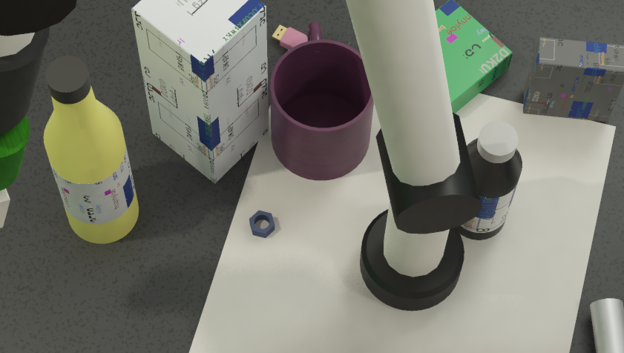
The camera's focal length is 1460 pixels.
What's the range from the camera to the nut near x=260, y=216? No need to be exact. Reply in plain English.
Measured from the camera, the nut near x=260, y=216 is 48 inches away.
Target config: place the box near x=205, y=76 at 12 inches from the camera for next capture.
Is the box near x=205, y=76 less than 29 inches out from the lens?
no
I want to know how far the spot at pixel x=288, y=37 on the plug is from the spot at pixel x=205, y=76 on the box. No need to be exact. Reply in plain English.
The distance from the spot at pixel x=288, y=37 on the plug to the spot at pixel x=205, y=76 on the box is 9 inches.
